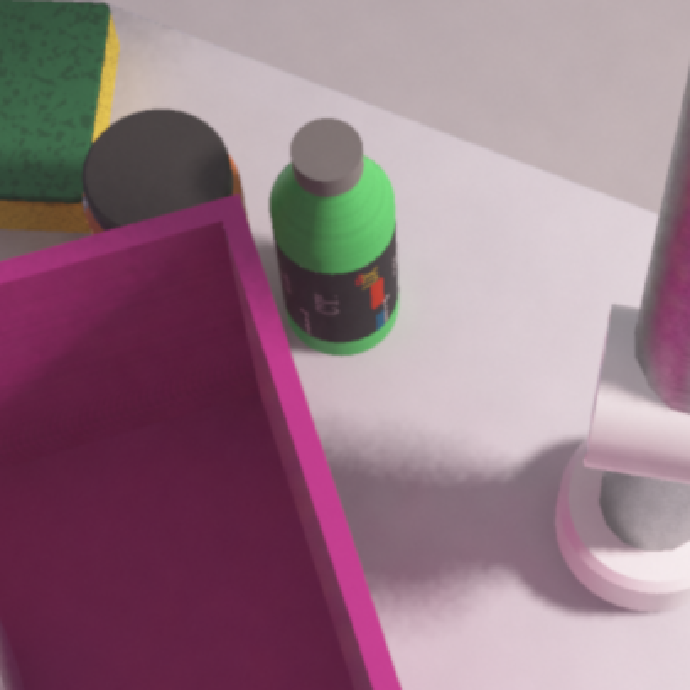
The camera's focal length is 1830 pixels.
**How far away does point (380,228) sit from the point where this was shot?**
78.6 cm

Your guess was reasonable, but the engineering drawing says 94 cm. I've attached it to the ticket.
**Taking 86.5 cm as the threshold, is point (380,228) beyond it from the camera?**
yes

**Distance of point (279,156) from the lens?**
110.4 cm

